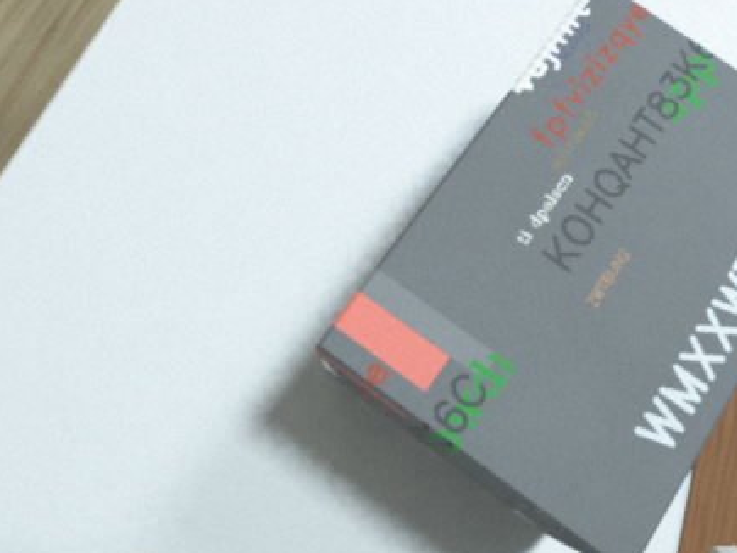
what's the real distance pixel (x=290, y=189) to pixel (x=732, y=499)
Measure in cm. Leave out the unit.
13.7
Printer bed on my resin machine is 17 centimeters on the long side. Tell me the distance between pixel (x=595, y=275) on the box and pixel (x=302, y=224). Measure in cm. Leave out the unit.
8.7
